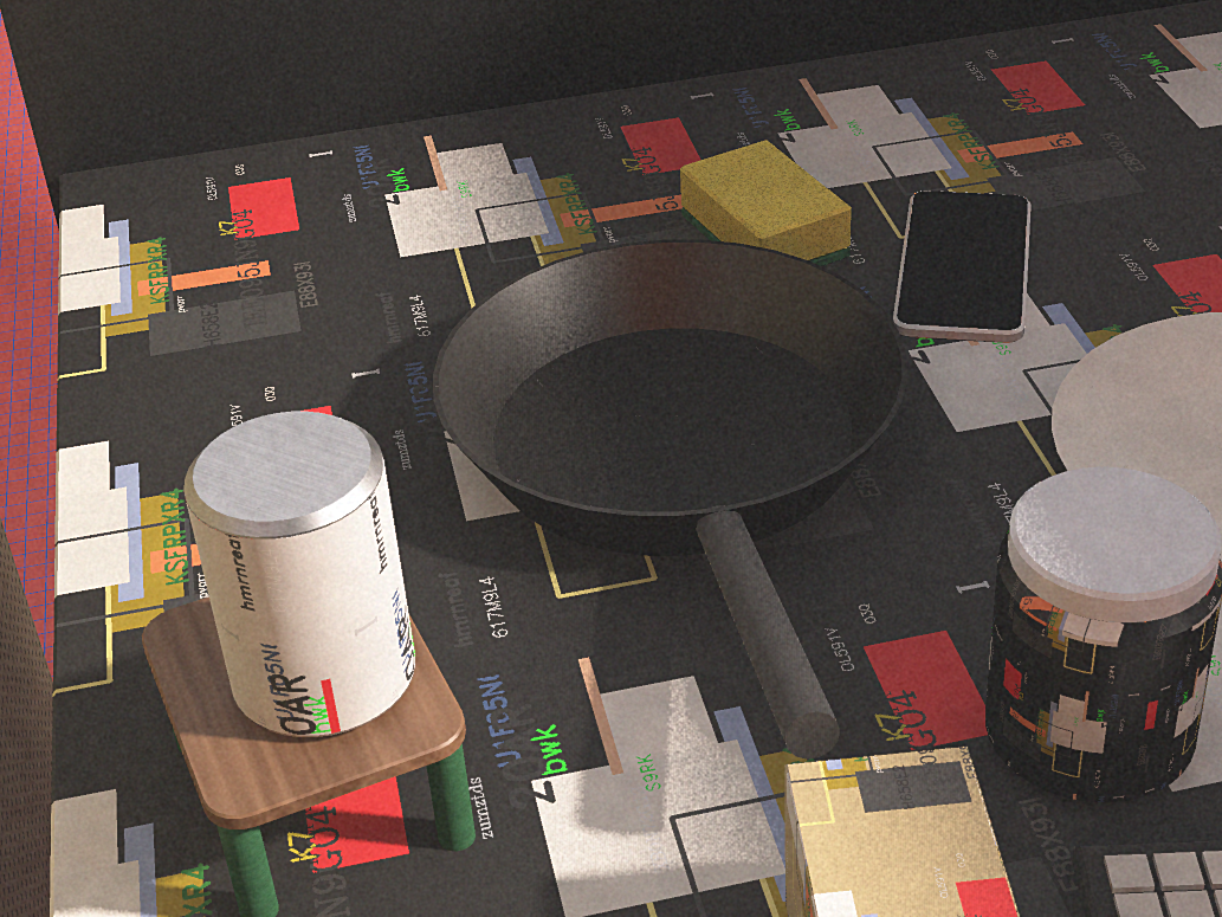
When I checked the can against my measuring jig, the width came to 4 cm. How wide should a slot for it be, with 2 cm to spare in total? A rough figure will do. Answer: 6 cm
